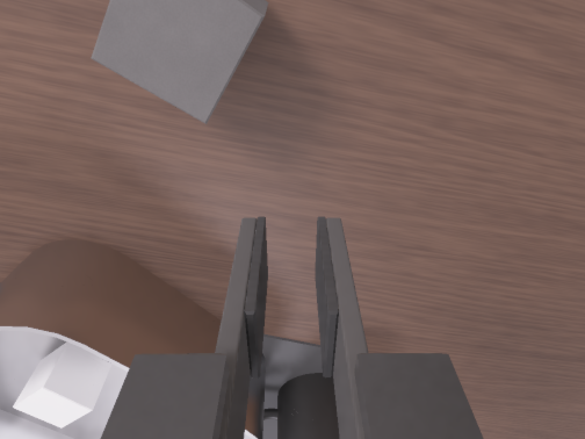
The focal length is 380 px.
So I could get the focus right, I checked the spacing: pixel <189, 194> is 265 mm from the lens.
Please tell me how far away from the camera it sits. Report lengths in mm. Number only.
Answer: 265
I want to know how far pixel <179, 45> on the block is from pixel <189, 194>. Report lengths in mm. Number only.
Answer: 121
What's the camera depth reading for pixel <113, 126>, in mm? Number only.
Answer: 235
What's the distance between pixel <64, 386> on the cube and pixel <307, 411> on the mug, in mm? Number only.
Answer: 213
